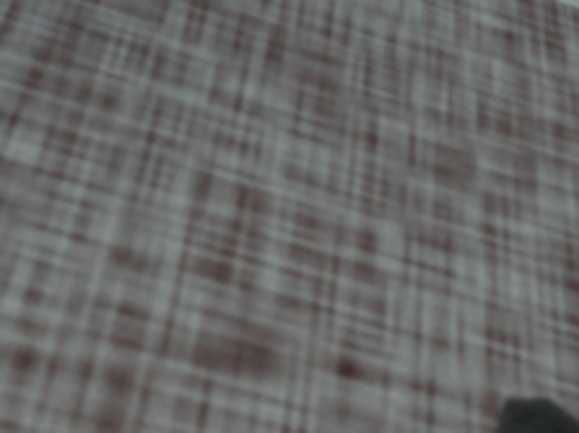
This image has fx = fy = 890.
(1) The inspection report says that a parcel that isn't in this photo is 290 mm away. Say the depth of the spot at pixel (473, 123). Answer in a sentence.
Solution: The spot at pixel (473, 123) has a depth from the camera of 297 mm.
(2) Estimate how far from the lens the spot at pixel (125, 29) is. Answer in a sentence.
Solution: The depth of the spot at pixel (125, 29) is 267 mm.
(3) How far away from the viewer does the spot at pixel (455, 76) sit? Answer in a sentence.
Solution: The camera sees the spot at pixel (455, 76) at a depth of 306 mm.
